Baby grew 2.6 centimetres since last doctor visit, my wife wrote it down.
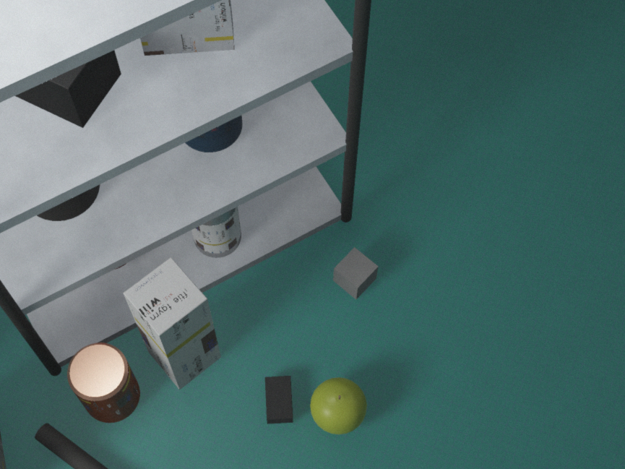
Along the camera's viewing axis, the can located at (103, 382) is 125 centimetres out.
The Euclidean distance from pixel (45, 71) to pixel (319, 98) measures 50.2 centimetres.
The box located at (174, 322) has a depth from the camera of 117.5 centimetres.
